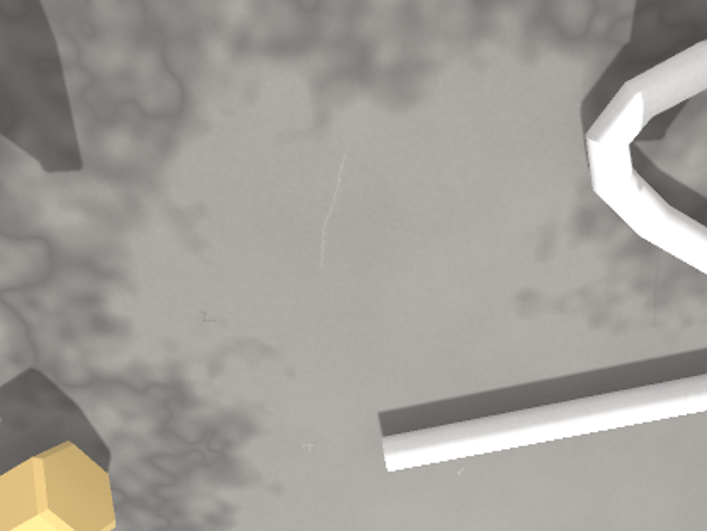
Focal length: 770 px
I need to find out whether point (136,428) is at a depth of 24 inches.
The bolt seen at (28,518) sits 5.1 inches from the camera.
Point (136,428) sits 5.7 inches from the camera.
